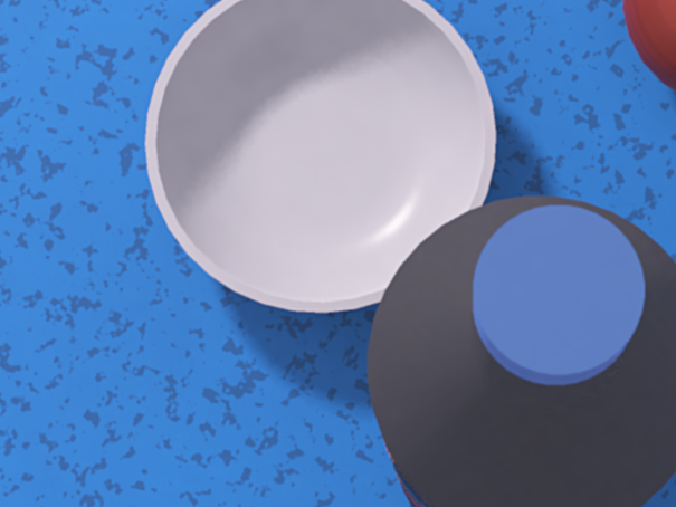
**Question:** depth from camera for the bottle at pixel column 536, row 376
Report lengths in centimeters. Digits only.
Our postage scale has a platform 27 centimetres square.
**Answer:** 43.9

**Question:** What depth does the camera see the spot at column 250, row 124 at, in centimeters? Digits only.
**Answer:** 74.6

